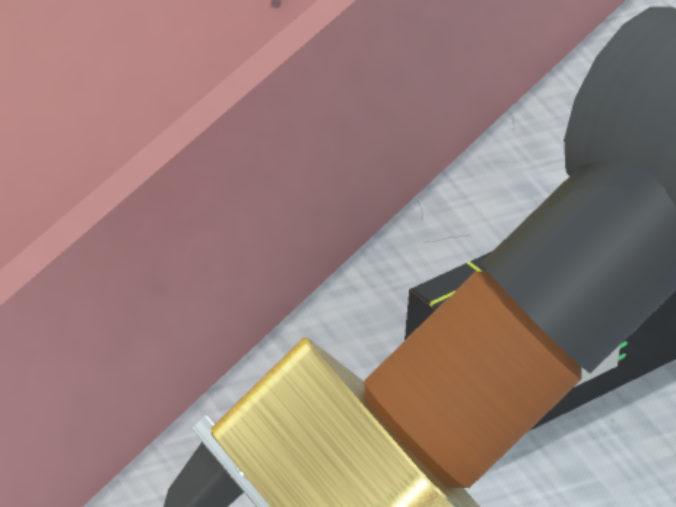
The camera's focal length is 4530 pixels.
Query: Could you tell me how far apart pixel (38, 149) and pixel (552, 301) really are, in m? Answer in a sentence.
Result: It comes to 0.48 metres.
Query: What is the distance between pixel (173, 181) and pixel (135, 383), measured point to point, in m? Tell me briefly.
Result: Approximately 0.08 metres.
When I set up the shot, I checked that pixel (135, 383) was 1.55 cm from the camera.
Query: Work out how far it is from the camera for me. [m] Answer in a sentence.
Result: That 1.55 cm doesn't fit this picture. I'd estimate 1.55 metres.
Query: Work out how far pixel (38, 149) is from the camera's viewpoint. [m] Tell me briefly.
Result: Roughly 1.71 metres from the viewpoint.
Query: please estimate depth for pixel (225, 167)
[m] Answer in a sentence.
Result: Its depth is about 1.55 metres.
